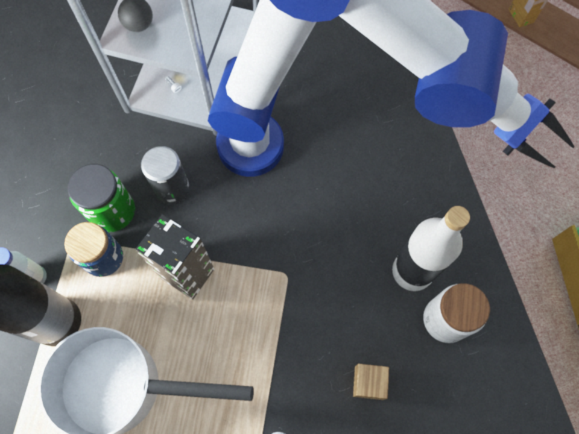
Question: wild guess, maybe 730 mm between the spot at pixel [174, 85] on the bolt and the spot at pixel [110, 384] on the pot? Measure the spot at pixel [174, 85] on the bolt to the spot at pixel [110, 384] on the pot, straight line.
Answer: ~575 mm

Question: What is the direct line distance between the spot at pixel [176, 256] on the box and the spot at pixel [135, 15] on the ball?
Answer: ~400 mm

